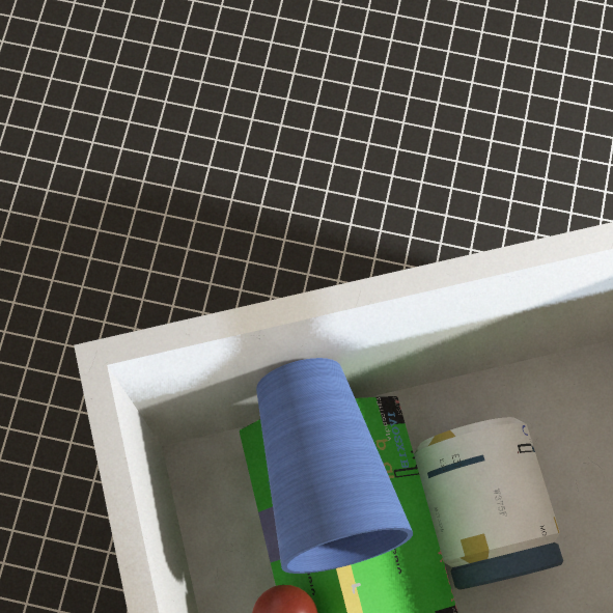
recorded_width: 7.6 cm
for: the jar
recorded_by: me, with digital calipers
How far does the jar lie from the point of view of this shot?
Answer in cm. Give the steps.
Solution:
True size = 7.6 cm (as stated)
Opposite edges: (431, 518), (545, 486)
Apparent size = √((545 − 431)² + (518 − 486)²) = 118 px
Focal length ≈ 880 px
Distance from the camera = focal length × true size ÷ apparent size = 880 × 7.6 ÷ 118 = 56.7 cm
